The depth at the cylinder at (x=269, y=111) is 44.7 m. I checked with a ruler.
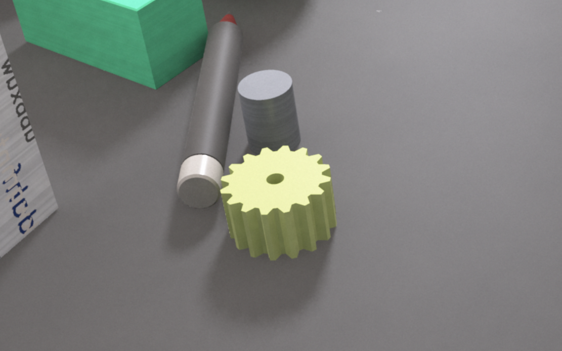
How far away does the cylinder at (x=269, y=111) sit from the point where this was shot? That 44.7 m doesn't fit this picture. I'd estimate 44.7 centimetres.
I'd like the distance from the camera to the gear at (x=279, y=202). 39.9 centimetres
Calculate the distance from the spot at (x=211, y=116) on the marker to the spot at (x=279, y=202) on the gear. 7.7 centimetres
